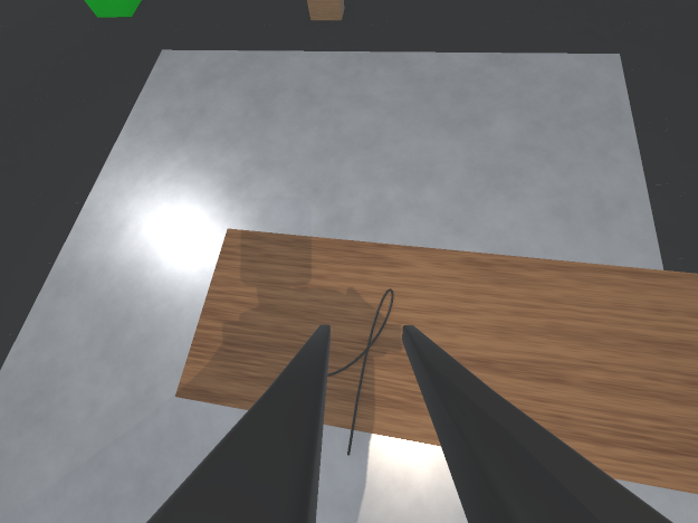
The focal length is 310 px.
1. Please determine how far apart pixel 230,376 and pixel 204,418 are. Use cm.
about 5.7 centimetres
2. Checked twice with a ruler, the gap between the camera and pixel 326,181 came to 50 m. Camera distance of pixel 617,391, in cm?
about 35.8 centimetres
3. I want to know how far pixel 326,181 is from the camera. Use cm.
50 m can't be right. It looks like about 50 centimetres.
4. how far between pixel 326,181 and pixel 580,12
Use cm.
about 192.5 centimetres
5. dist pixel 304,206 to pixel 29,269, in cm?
about 154.7 centimetres
